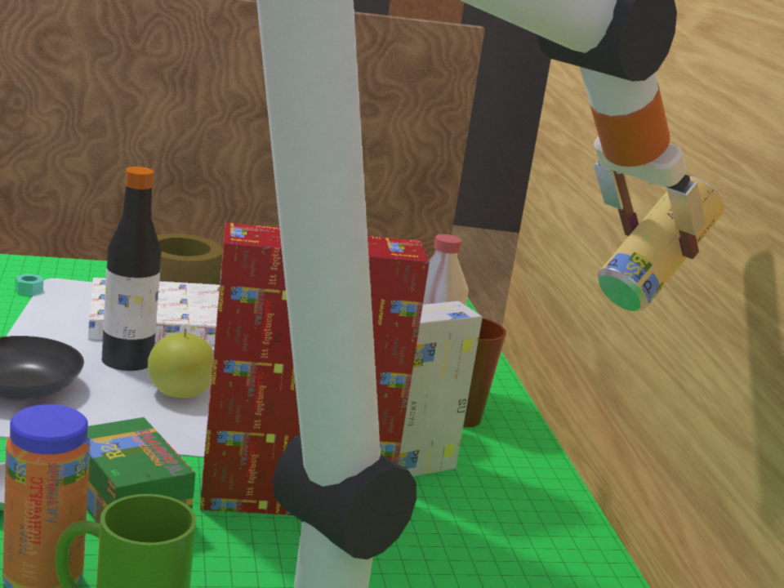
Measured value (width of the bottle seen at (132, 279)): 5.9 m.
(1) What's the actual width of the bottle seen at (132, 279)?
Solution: That 5.9 m doesn't fit this picture. I'd estimate 5.9cm.
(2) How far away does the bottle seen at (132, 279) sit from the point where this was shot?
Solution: 134.1cm
